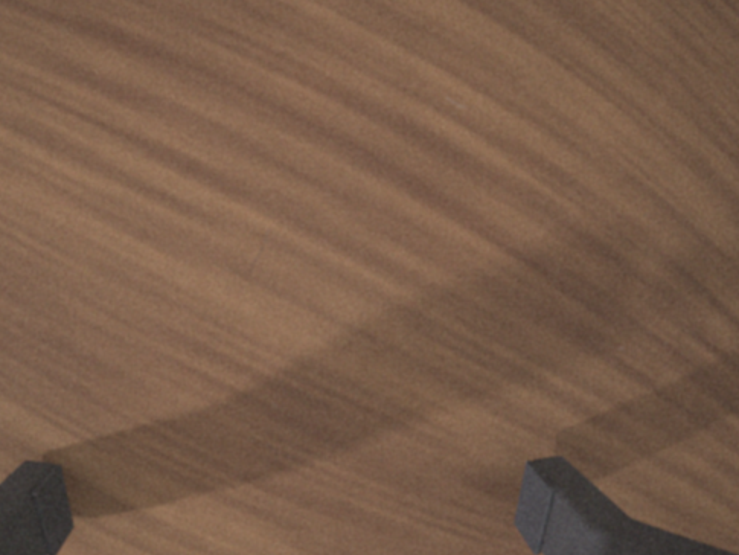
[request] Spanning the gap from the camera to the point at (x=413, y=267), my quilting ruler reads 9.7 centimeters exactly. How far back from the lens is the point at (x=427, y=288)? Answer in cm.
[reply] 9.8 centimeters
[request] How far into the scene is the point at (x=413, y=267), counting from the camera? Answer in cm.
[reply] 9.7 centimeters
